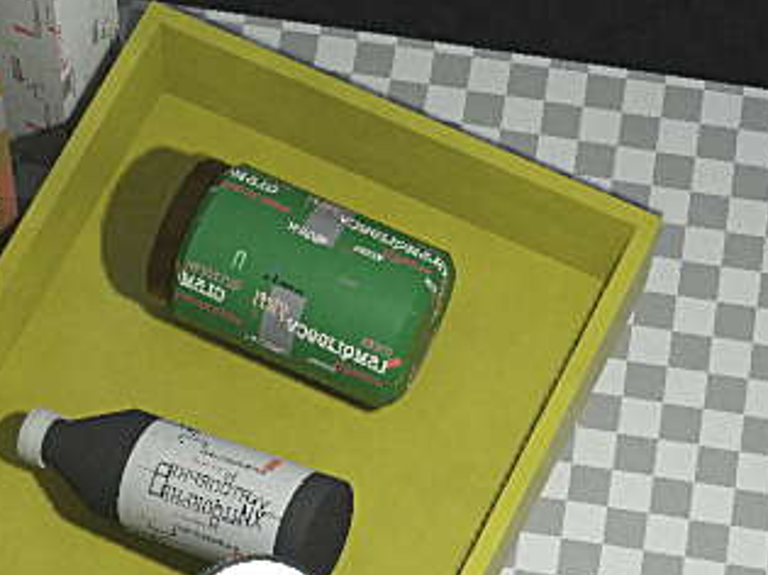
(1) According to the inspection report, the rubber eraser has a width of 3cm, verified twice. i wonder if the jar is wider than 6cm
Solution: yes
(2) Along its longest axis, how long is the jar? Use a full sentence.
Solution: The overall length of the jar works out to 15cm.
